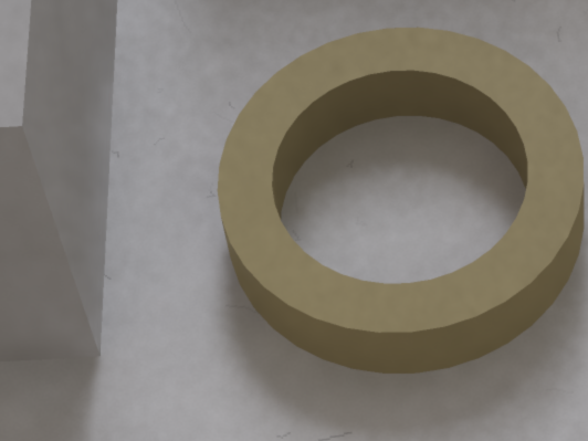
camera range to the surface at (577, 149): 72.8cm
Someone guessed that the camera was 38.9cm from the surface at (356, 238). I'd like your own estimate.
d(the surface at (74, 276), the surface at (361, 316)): 8.3cm
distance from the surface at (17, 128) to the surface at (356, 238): 14.7cm
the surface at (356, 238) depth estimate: 74.8cm
